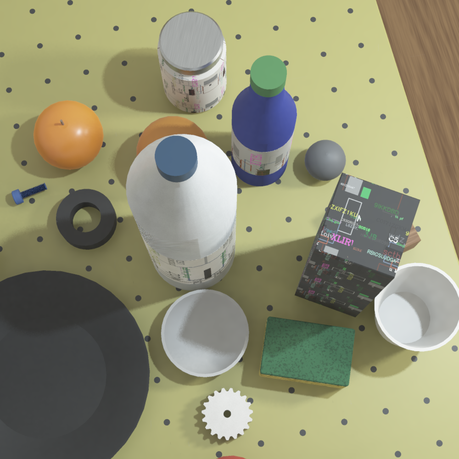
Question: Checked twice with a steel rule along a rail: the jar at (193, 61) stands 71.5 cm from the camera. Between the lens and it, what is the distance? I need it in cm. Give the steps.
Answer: Depth ≈ 71.5 cm (given)
So the depth is 71.5 cm.
